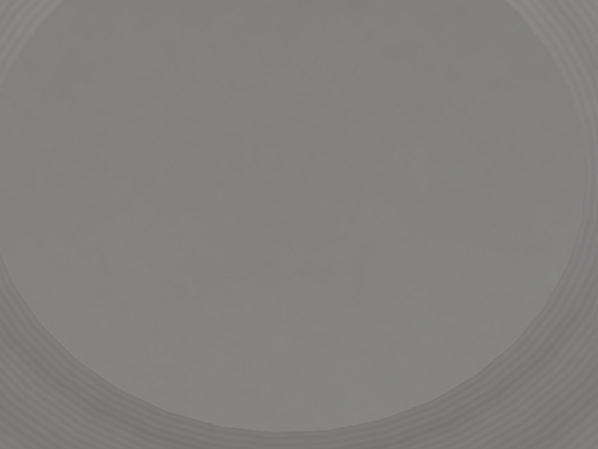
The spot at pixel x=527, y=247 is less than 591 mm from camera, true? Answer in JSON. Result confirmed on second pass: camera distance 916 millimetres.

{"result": false}

